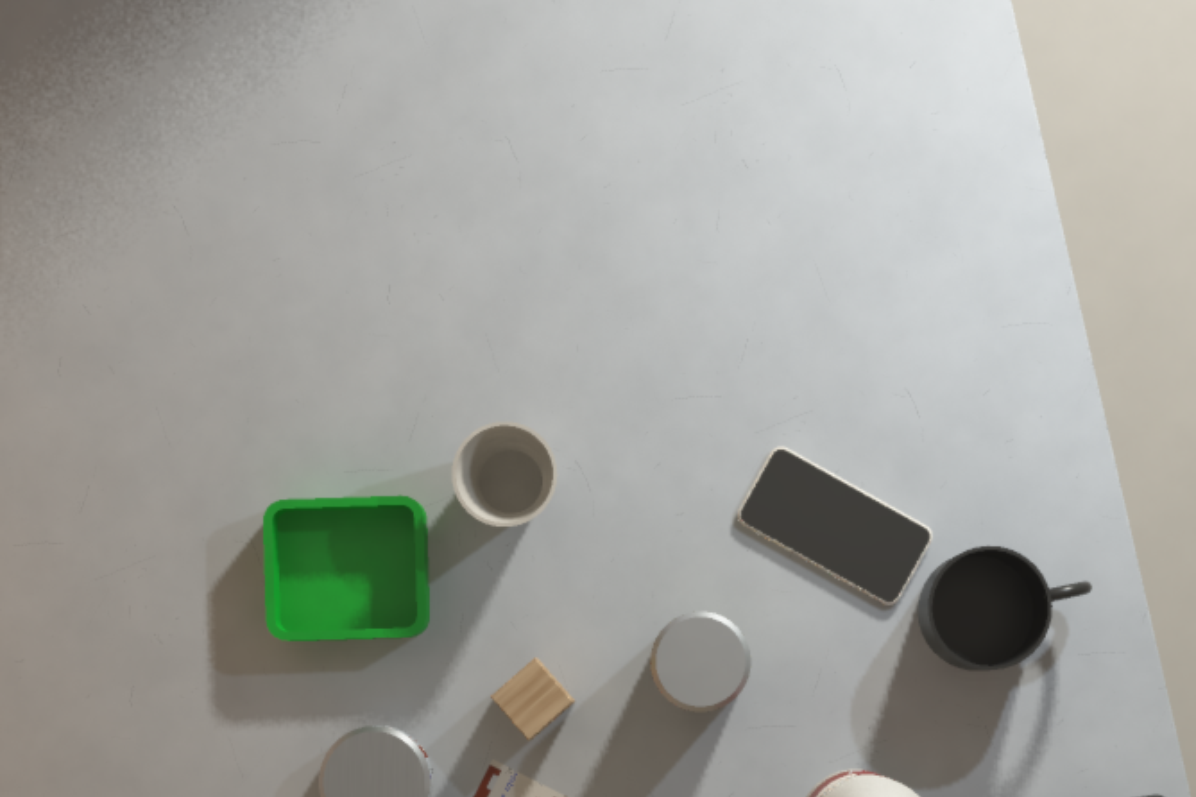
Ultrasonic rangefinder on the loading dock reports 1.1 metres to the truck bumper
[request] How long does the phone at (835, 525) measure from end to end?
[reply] Along its longest axis, the phone at (835, 525) measures 0.14 metres.
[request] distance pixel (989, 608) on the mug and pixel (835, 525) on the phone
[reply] A string stretched from pixel (989, 608) on the mug to pixel (835, 525) on the phone would measure 0.13 metres.
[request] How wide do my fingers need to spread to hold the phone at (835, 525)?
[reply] For the phone at (835, 525), the width is 0.07 metres.
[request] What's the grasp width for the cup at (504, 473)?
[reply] The span of the cup at (504, 473) from edge to edge is 0.08 metres.
